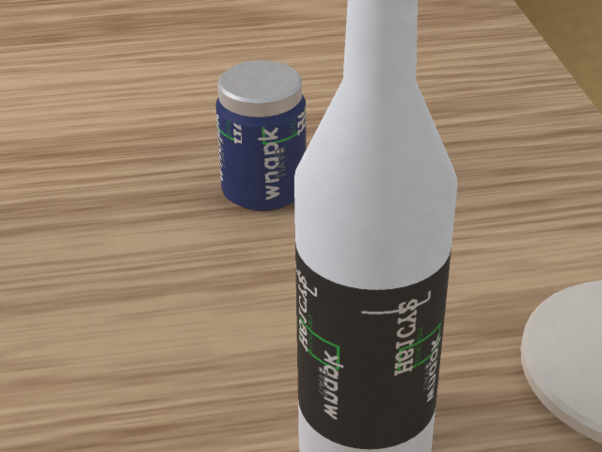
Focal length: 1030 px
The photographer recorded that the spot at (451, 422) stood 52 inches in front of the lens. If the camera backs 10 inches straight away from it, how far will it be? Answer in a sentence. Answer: It works out to 62 inches.
